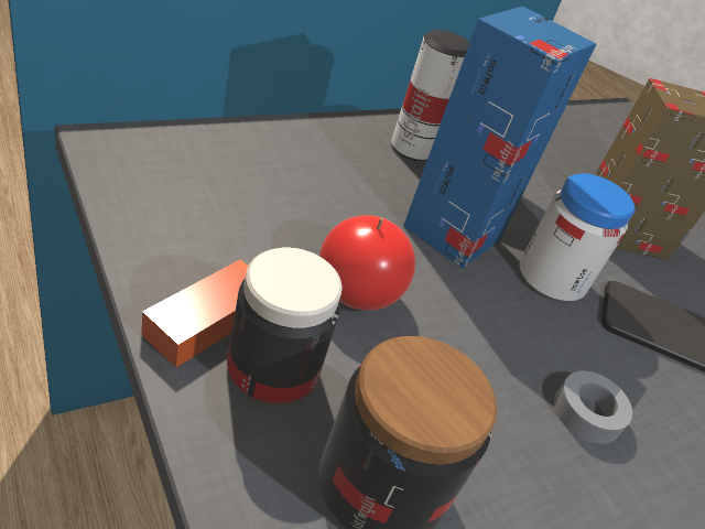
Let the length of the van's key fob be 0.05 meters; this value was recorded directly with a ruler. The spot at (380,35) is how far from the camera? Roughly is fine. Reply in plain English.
In camera coordinates, the spot at (380,35) has a depth of 1.02 meters.
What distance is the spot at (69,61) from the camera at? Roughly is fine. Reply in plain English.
The z-distance from the camera to the spot at (69,61) is 0.84 meters.
